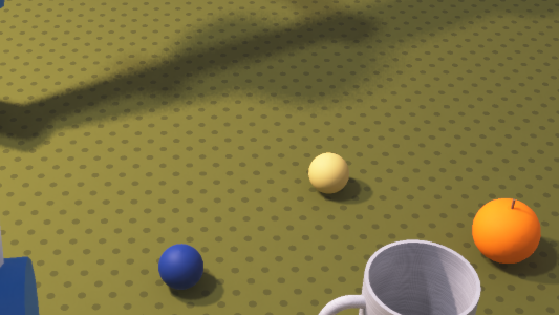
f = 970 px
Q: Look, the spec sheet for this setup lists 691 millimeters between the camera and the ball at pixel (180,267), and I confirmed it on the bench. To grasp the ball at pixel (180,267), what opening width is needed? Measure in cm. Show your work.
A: Depth ≈ 69.1 cm (from the question)
Opposite edges: (158, 266), (202, 266)
Apparent size = 202 − 158 = 44 px
Physical size = depth × apparent size / focal length = 69.1 × 44 / 970 = 3.1 cm
